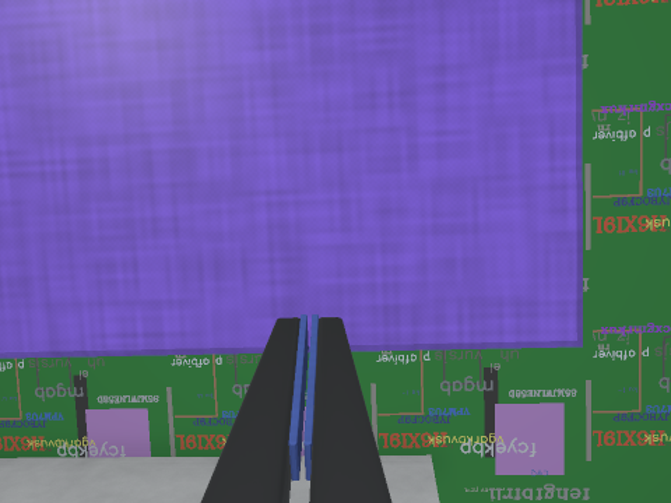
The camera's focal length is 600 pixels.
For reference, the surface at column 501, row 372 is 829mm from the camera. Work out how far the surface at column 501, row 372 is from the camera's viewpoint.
I'll go with the given 829mm.
